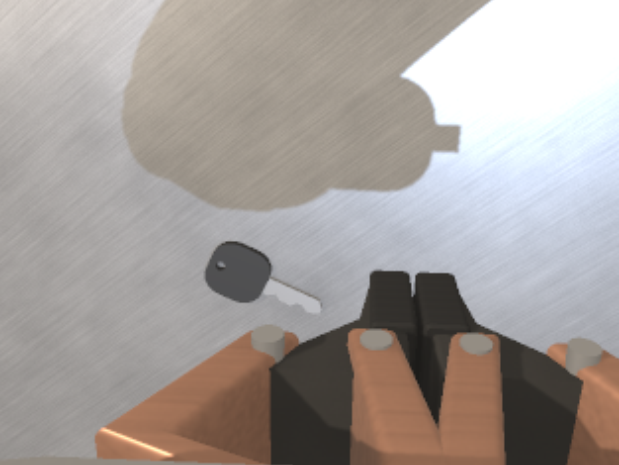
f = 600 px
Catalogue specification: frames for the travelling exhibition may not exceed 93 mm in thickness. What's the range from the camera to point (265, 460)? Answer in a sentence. It's about 88 mm away.
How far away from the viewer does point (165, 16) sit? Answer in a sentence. I'd say 219 mm.
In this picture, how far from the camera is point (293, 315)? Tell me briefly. Looks like 267 mm.
